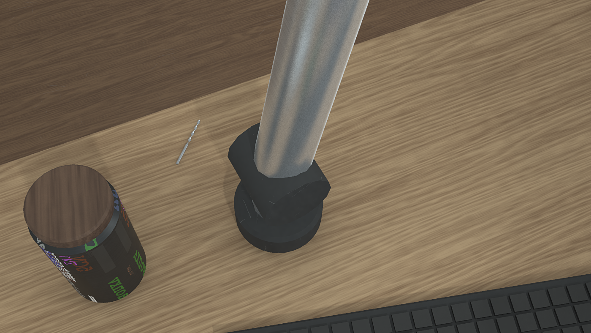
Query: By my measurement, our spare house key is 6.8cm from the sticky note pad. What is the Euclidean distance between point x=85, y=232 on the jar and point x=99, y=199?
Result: 2.9cm
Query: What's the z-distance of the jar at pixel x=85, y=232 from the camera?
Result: 50.9cm
